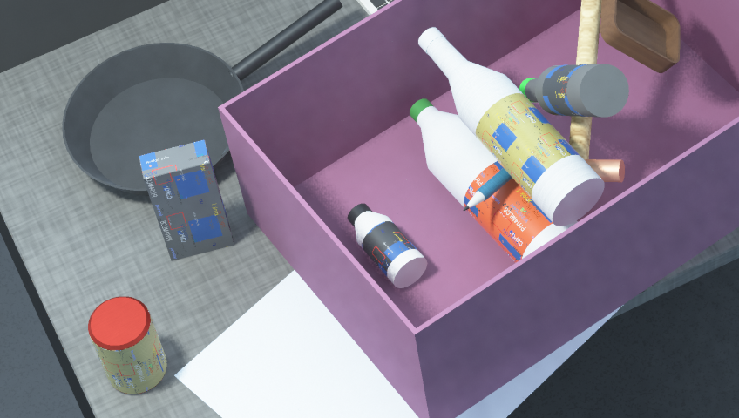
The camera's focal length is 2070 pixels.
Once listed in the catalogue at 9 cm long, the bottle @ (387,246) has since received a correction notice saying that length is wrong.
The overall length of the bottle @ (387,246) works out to 12 cm.
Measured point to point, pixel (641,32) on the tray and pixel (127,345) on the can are 73 cm apart.
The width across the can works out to 7 cm.
